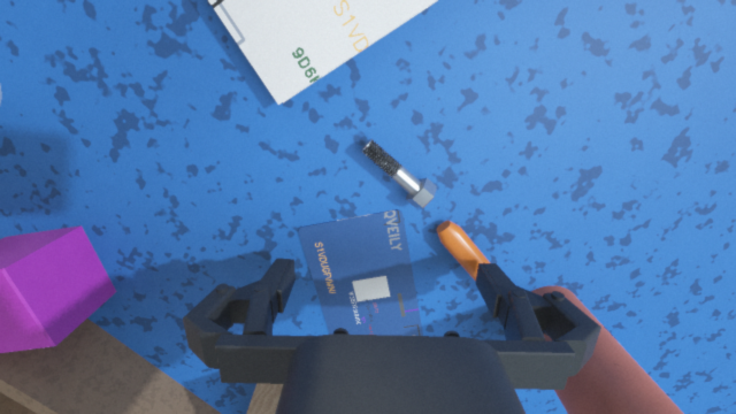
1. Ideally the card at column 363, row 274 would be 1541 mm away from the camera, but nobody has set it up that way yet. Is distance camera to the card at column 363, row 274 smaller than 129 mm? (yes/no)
no
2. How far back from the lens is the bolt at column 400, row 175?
The bolt at column 400, row 175 has a depth from the camera of 151 mm.
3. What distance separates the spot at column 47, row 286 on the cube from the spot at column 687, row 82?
Between the spot at column 47, row 286 on the cube and the spot at column 687, row 82, the distance is 295 mm.
